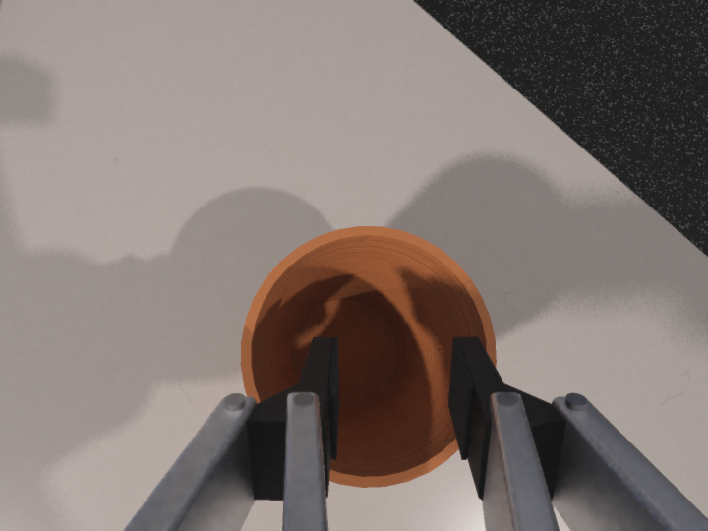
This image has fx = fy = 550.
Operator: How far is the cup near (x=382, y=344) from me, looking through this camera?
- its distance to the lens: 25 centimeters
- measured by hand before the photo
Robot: 25 centimeters
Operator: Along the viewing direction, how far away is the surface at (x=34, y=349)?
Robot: 24 centimeters
